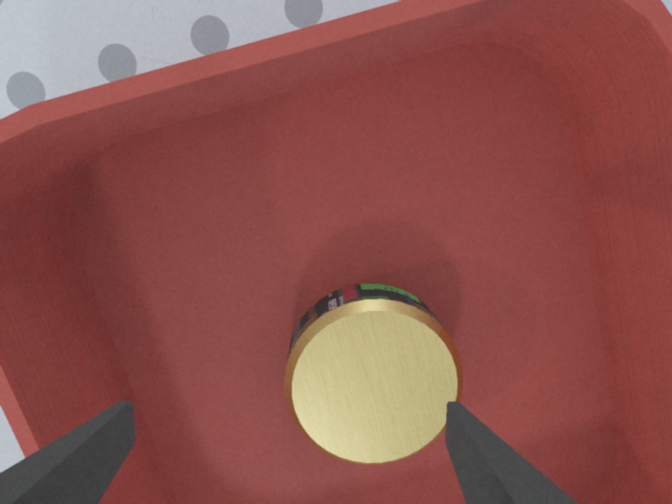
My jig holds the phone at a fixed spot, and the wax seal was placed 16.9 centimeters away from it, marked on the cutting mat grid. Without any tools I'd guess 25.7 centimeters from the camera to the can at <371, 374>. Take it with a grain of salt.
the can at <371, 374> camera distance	20.8 centimeters.
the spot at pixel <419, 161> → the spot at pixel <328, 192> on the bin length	4.8 centimeters.
